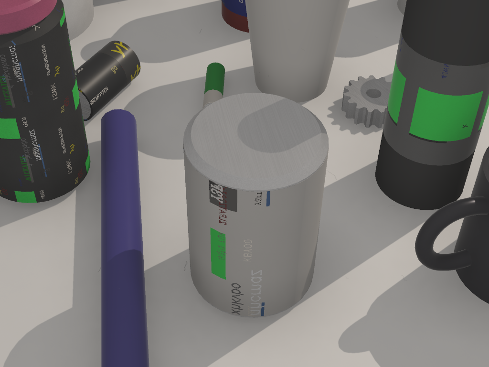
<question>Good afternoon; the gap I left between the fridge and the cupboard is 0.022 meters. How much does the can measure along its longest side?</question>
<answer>About 0.126 meters</answer>
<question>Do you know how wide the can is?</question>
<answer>About 0.071 meters</answer>
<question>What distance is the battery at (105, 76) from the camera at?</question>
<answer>About 0.555 meters</answer>
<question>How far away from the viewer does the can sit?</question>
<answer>About 0.368 meters</answer>
